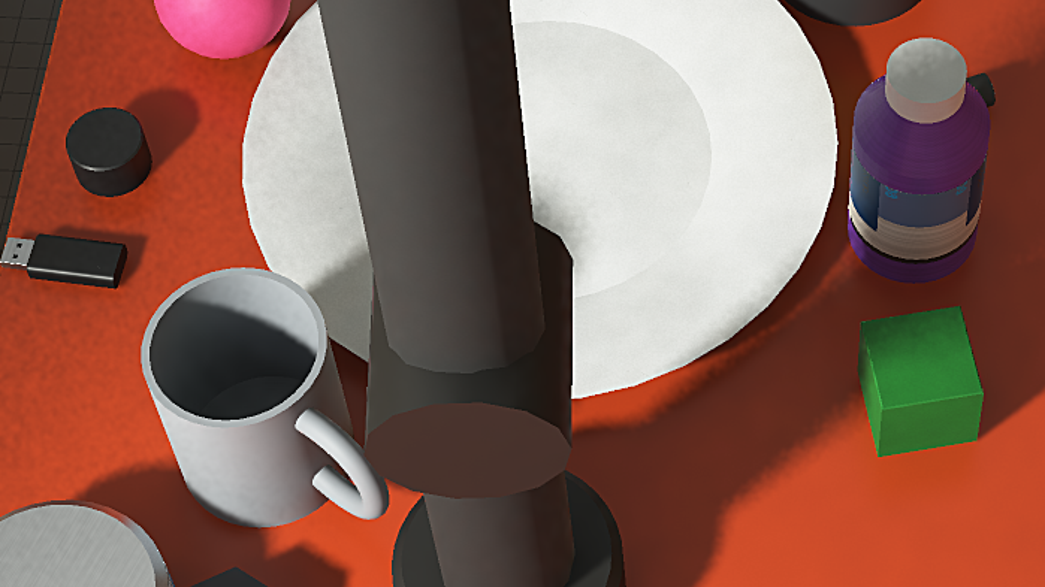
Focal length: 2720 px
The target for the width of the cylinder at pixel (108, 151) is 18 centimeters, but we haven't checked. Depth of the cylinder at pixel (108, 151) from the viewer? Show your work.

True size ≈ 3.0 cm
Opposite edges: (72, 164), (145, 140)
Apparent size = sqrt((145 - 72)^2 + (164 - 140)^2) = 77 px
Distance = focal length * true size / apparent size = 2720 * 3.0 / 77 = 106.0 cm
